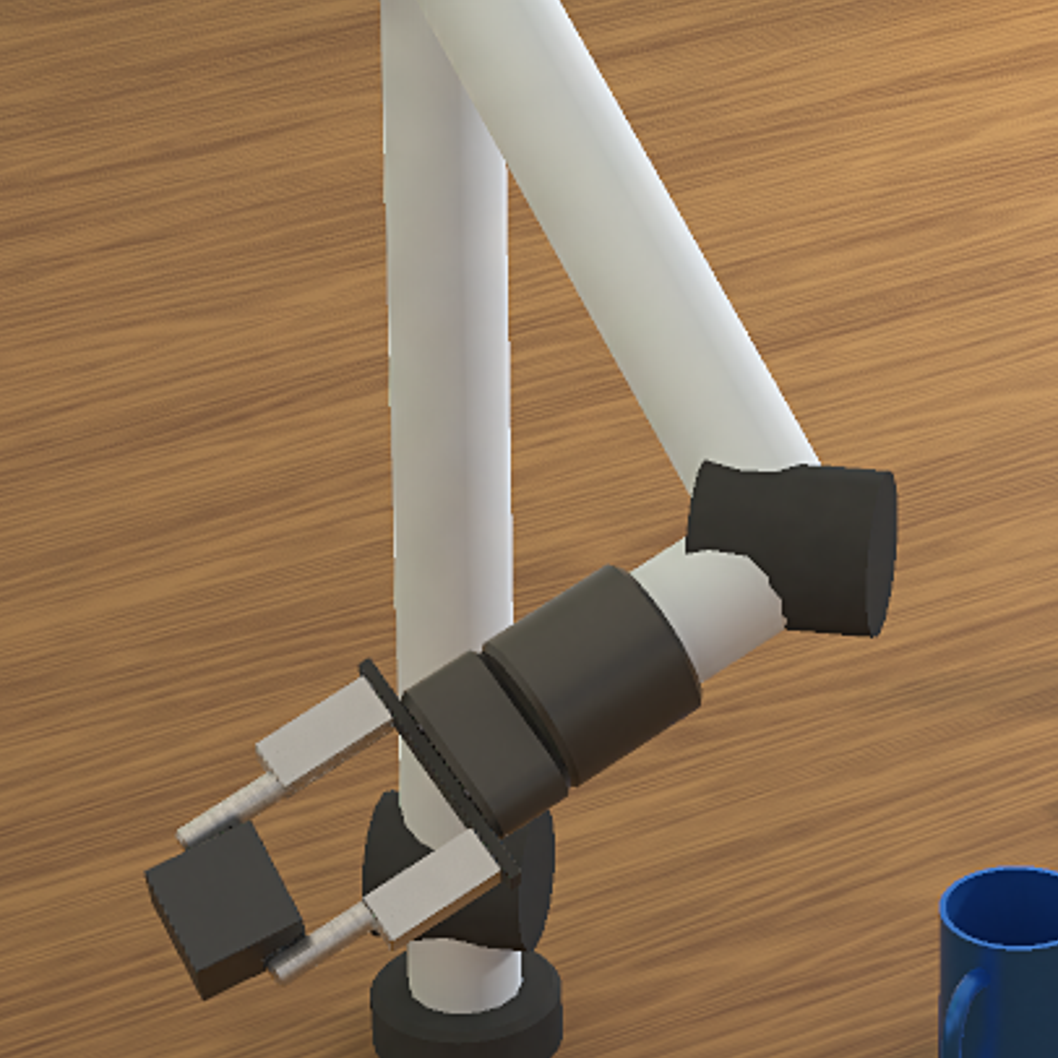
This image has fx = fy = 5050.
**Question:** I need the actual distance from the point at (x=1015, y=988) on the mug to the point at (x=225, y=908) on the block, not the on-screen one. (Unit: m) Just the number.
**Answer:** 0.49

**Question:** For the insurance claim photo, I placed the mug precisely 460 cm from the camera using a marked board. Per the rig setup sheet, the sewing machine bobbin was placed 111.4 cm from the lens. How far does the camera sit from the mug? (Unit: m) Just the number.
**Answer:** 4.6

